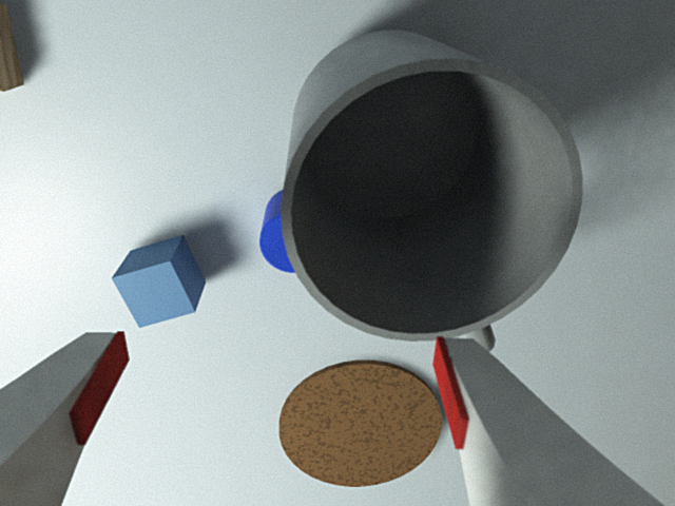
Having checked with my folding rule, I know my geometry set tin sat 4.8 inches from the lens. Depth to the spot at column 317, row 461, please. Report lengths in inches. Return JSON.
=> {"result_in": 13.1}
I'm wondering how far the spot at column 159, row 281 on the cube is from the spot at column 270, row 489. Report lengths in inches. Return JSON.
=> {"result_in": 7.1}
